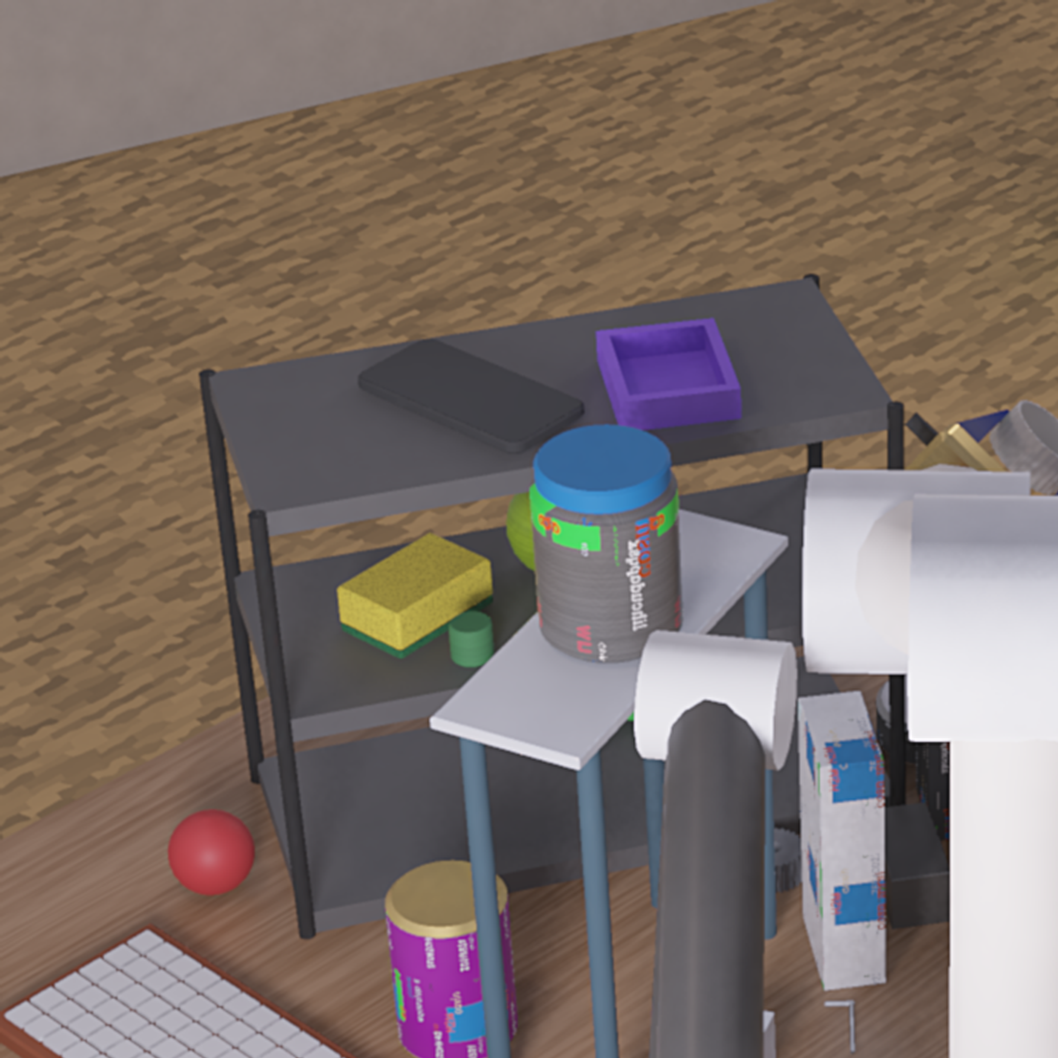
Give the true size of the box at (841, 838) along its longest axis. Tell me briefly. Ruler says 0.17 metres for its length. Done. That's given as 0.17 metres.
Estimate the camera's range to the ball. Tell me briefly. It's 2.08 metres away.
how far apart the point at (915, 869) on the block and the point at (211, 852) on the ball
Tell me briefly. I get 0.41 metres.
